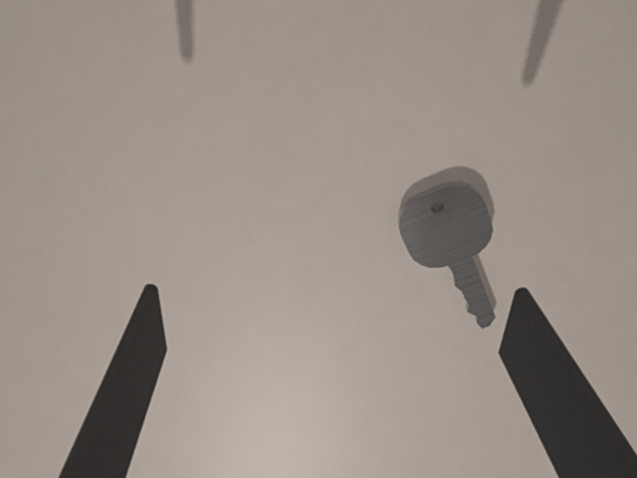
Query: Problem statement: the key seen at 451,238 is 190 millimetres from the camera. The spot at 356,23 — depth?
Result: 157 millimetres
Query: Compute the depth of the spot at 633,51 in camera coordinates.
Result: 161 millimetres
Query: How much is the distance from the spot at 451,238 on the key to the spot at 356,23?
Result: 82 millimetres
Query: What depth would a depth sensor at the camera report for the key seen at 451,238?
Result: 190 millimetres
